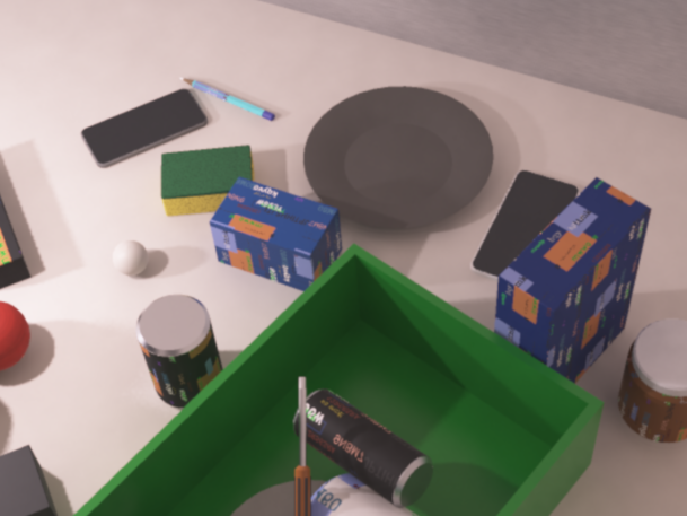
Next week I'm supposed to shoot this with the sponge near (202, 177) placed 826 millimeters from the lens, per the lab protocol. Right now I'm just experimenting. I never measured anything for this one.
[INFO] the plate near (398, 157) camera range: 1477 millimeters.
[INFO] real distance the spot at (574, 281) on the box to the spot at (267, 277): 398 millimeters.
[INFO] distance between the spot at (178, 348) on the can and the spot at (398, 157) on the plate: 413 millimeters.
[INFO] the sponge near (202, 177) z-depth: 1431 millimeters.
